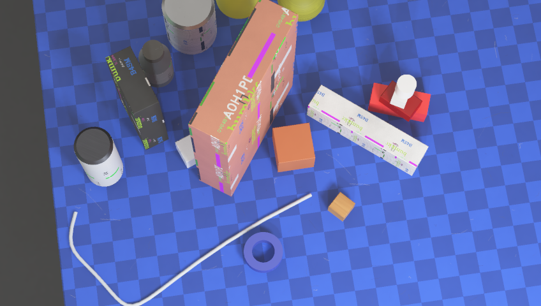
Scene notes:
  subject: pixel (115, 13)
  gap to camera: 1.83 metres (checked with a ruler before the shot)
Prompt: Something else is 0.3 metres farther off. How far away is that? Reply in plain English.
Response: That comes to 2.13 metres.

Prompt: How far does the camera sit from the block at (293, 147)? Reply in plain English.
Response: 1.72 metres from the camera.

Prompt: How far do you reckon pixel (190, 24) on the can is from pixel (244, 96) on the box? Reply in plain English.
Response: 0.25 metres

